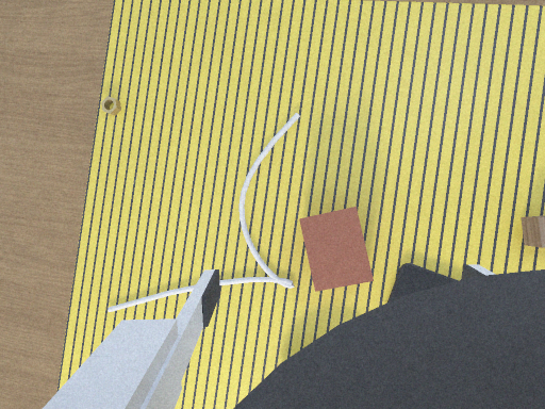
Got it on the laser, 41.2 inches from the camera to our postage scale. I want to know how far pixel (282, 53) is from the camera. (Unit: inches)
15.1 inches
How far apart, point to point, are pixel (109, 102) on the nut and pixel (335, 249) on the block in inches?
13 inches
